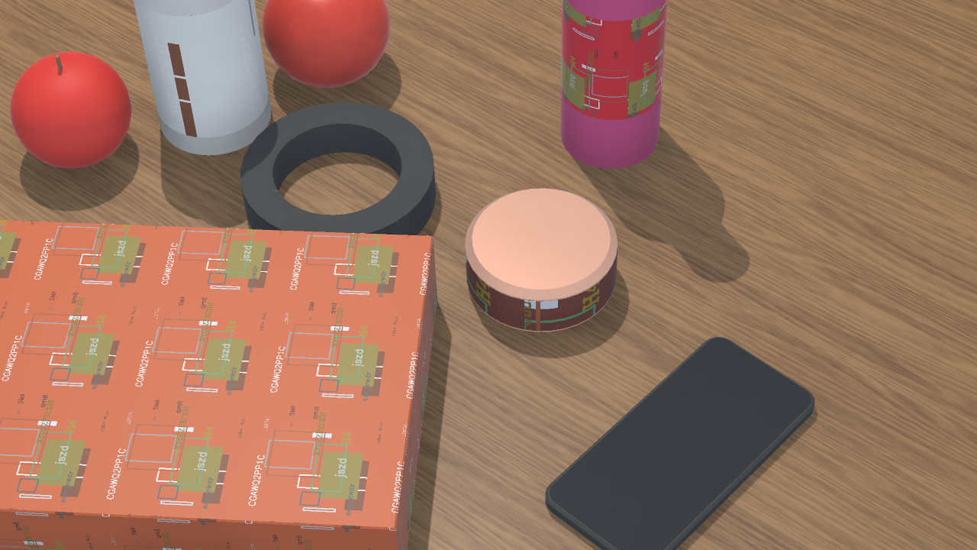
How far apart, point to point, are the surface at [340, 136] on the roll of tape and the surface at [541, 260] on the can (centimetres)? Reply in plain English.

Looks like 17.3 centimetres.

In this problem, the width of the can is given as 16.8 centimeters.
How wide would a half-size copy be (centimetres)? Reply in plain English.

It works out to 8.4 centimetres.

